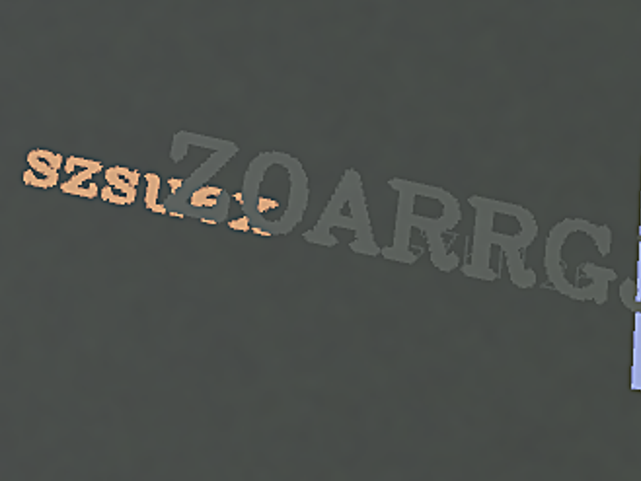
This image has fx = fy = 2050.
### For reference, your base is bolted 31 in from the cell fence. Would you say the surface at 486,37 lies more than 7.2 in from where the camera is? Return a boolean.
true

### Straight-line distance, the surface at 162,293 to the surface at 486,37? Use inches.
1.8

